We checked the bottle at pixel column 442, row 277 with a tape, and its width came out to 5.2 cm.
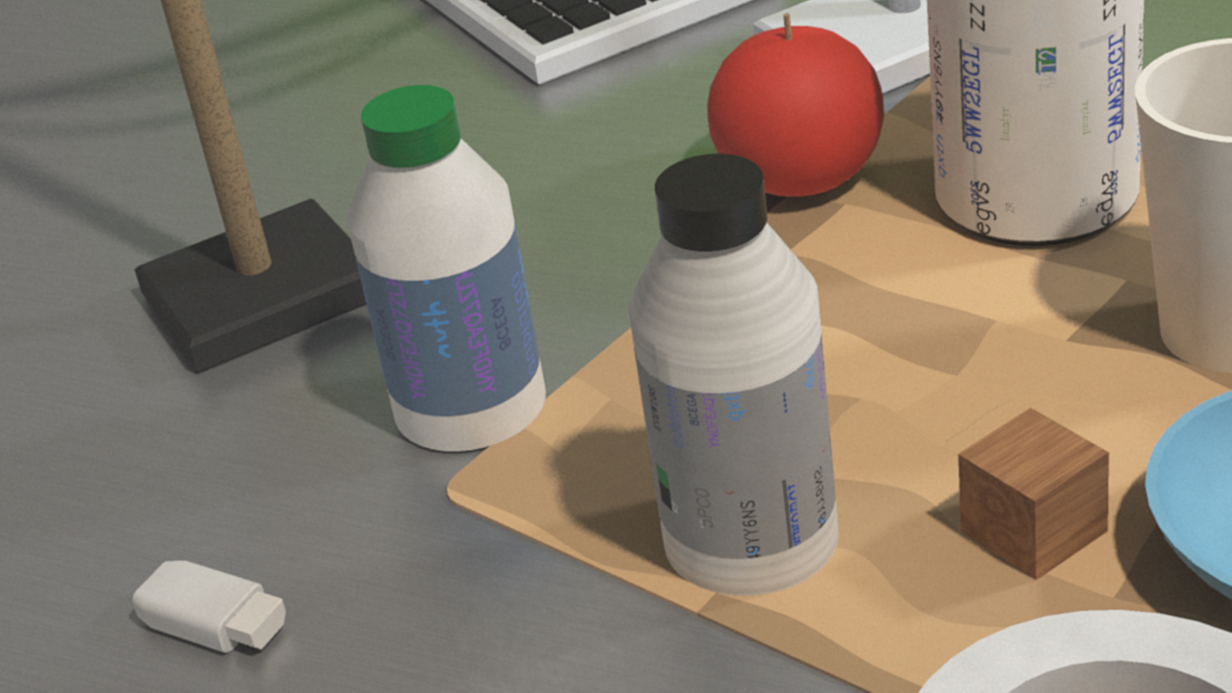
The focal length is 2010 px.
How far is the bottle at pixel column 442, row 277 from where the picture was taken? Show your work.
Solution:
Physical size = 5.2 cm (as stated)
Edges: (361, 283), (519, 251)
Apparent size = sqrt((519 - 361)^2 + (283 - 251)^2) = 161 px
Depth = focal length * physical size / apparent size = 2010 * 5.2 / 161 = 64.9 cm
